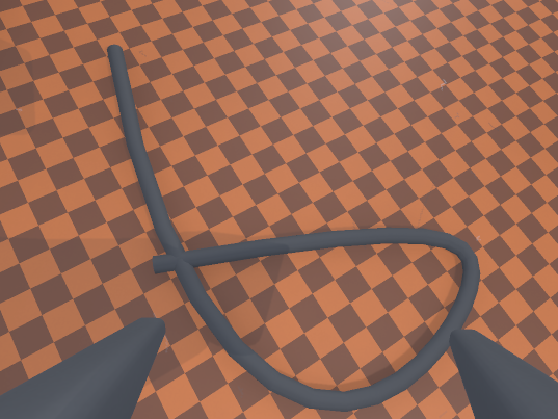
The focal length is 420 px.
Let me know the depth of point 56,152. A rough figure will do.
0.17 m

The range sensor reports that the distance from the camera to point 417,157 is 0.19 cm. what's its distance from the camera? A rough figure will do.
I think there's been a mix-up: it looks like 0.19 m, not 0.19 cm.

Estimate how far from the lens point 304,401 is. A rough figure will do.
0.14 m

